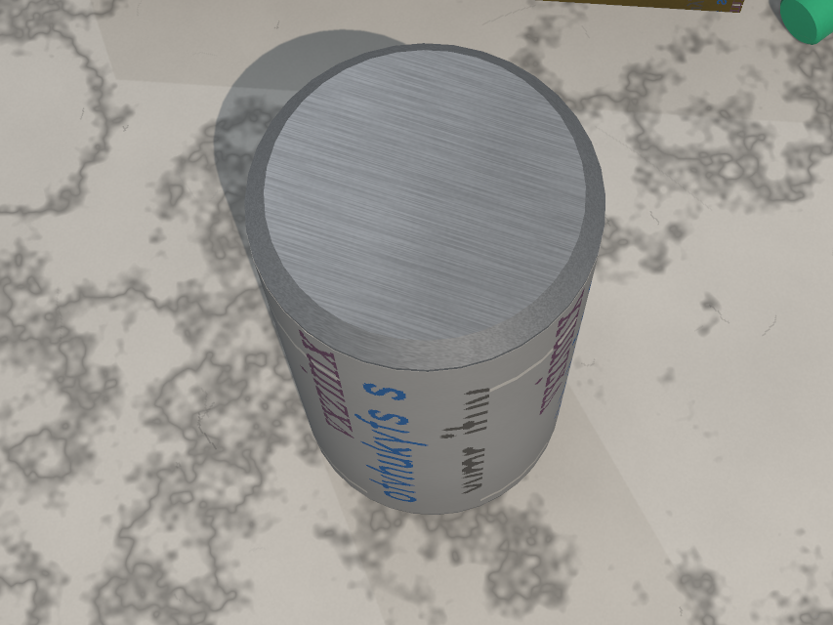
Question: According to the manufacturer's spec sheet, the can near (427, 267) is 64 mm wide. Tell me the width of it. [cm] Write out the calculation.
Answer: Physical size ≈ 6.4 cm, as given
There's nothing to calculate: the width is 6.4 cm.
